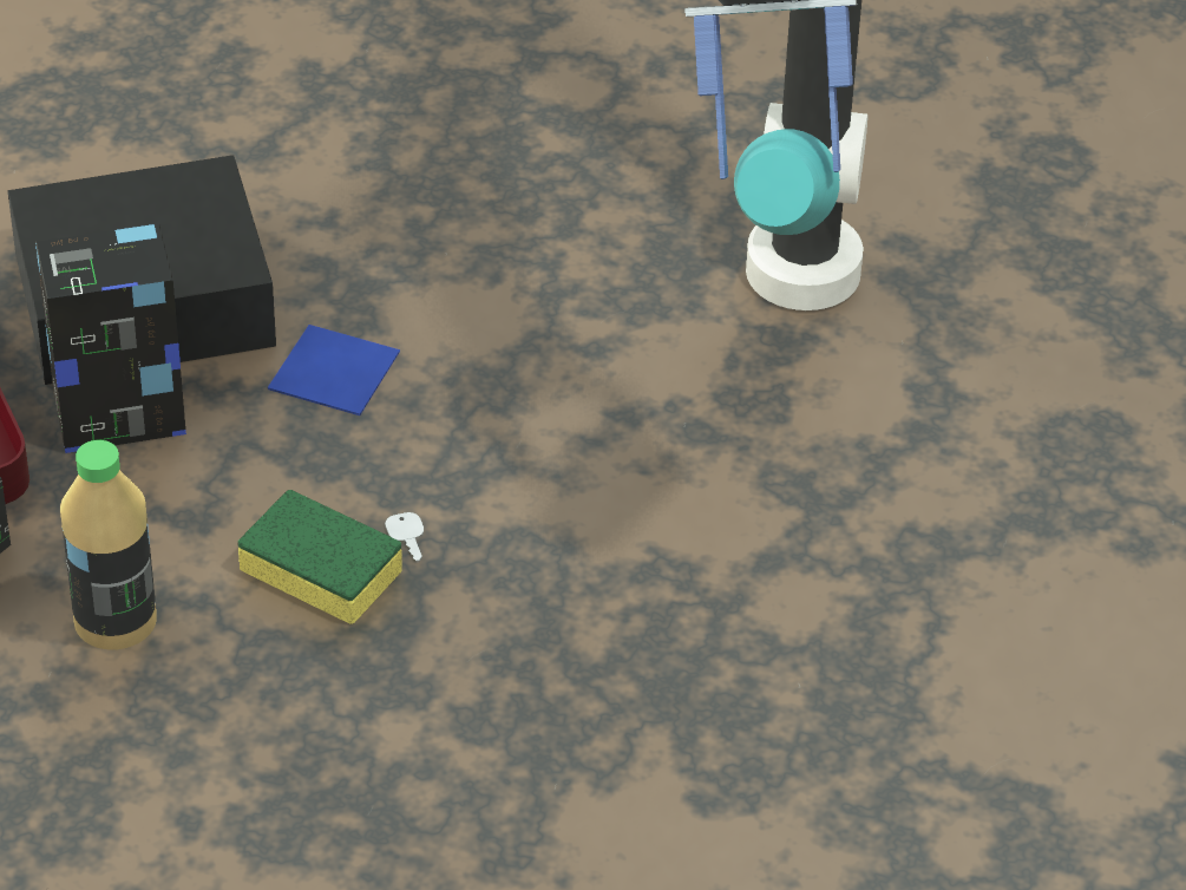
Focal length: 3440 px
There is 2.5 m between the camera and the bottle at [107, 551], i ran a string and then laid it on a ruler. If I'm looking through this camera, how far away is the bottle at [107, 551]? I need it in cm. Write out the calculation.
Depth ≈ 250.0 cm, as given
No estimate is needed, so the answer is 250.0 cm.
